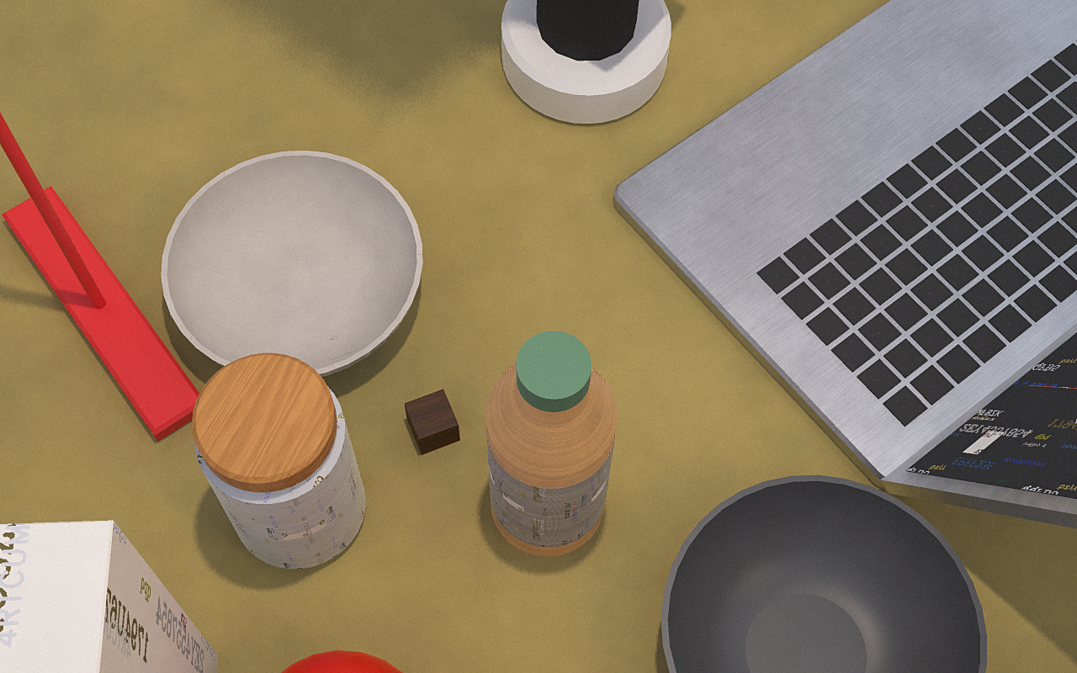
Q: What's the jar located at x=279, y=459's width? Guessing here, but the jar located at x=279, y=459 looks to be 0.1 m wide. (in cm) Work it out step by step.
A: Depth: about 62.4 cm
Edges: (209, 481), (350, 441)
Span in pixels = sqrt((350 - 209)^2 + (481 - 441)^2) = 147 px
Focal length: about 1450 px
True span = depth * span in pixels / focal length = 62.4 * 147 / 1450 = 6.3 cm
